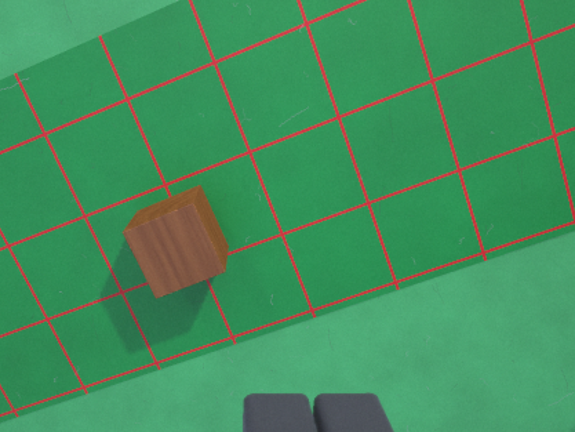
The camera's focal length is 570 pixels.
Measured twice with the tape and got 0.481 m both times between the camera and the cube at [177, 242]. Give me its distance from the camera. 0.481 m
